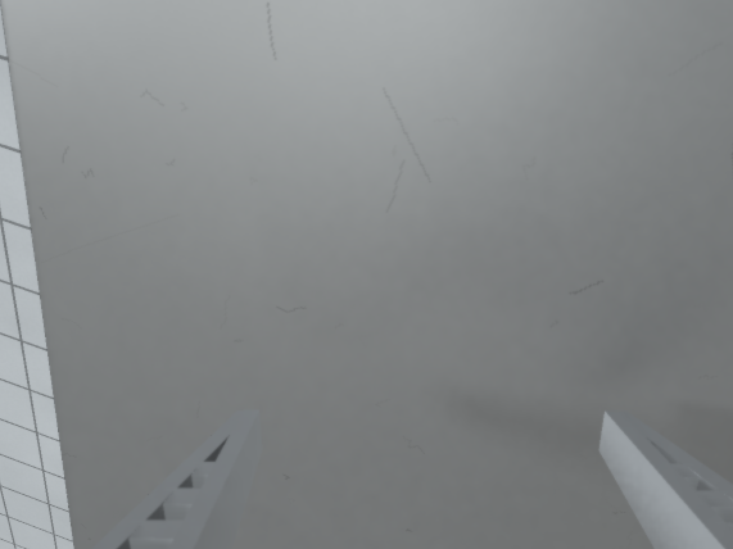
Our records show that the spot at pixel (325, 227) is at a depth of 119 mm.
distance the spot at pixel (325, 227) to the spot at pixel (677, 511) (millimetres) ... 85
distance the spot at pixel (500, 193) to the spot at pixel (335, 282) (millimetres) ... 44
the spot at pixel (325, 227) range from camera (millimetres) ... 119
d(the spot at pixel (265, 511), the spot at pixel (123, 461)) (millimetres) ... 53
